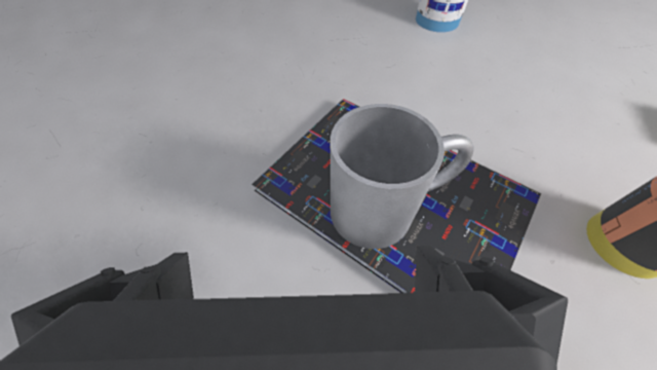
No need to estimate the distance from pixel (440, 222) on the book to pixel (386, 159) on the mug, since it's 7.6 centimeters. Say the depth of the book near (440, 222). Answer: 26.6 centimeters
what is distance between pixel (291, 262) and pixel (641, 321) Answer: 28.4 centimeters
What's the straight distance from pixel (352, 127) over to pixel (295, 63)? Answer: 25.1 centimeters
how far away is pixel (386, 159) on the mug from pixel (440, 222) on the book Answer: 7.6 centimeters
